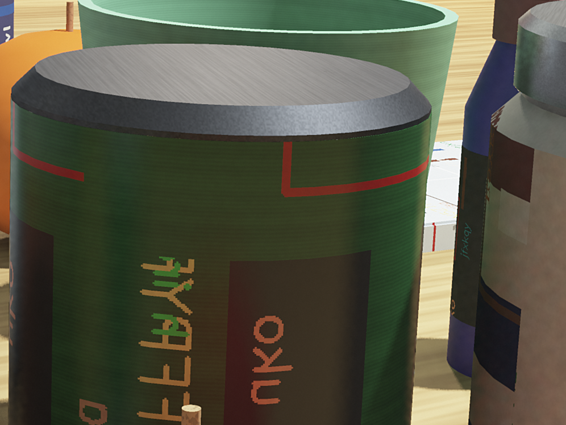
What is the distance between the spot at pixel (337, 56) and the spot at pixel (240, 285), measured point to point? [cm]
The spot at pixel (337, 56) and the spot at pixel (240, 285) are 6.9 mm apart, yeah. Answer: About 6.9 centimetres, going by the photo. Is 6.9 mm a typo?
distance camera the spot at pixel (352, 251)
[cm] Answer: 28 centimetres.
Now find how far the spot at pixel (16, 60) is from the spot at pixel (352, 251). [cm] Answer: 31.3 centimetres.
